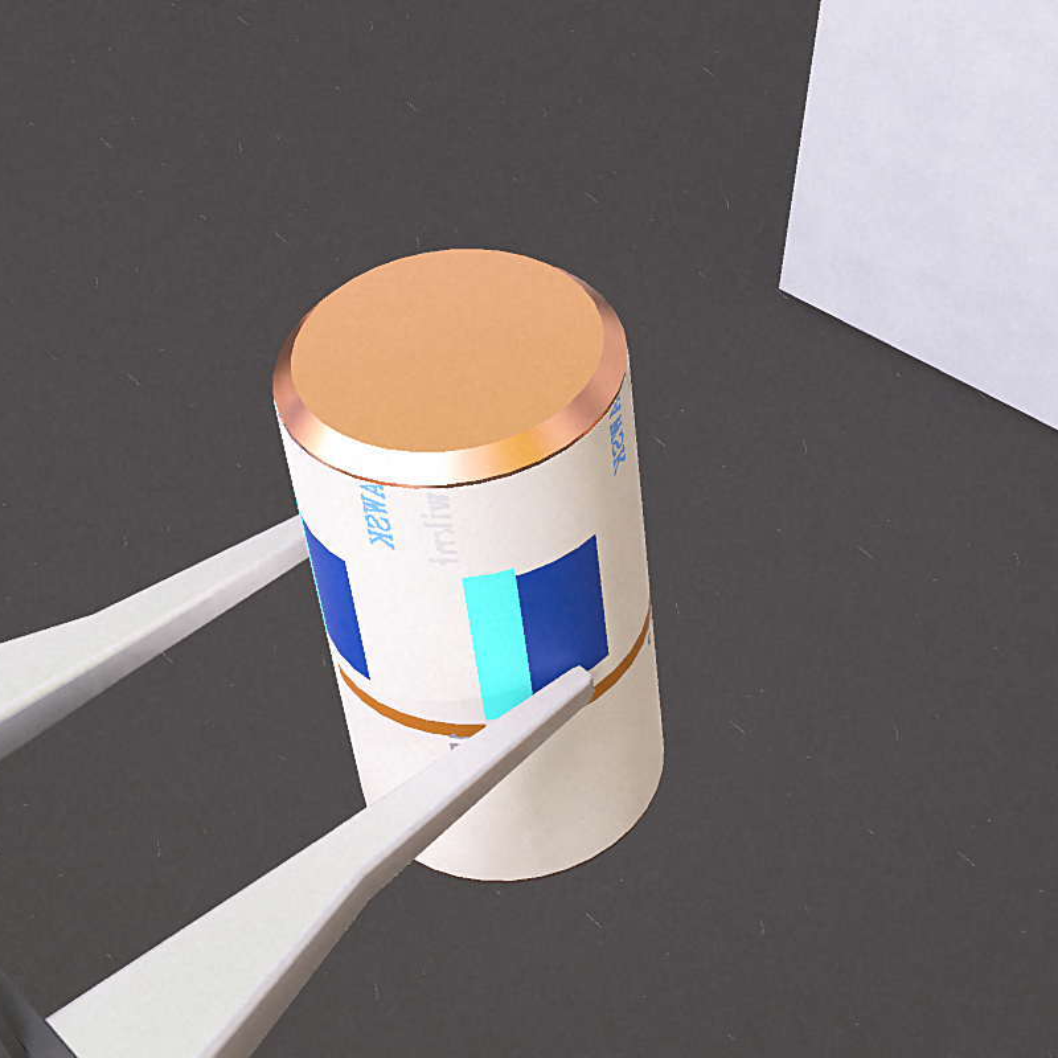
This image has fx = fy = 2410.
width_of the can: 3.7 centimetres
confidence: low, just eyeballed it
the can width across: 6.3 centimetres
